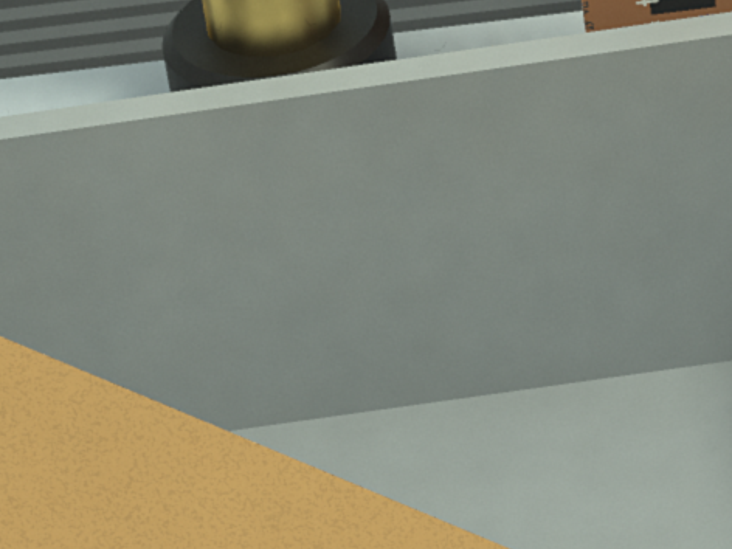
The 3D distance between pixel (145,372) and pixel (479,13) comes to 1.73 meters.
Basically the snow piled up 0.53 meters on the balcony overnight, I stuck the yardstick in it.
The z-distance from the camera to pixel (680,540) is 1.41 meters.
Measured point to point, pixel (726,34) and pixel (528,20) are 0.25 meters apart.
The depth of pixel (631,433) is 1.46 meters.
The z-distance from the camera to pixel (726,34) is 1.41 meters.
